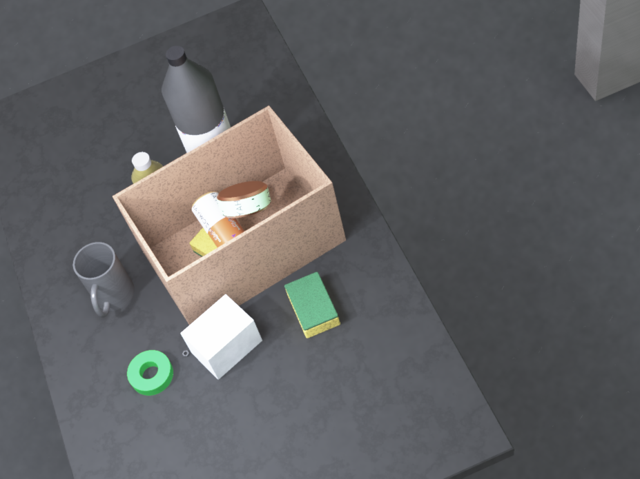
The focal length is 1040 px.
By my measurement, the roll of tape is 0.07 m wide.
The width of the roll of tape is 0.07 m.
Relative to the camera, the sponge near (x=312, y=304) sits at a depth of 1.65 m.
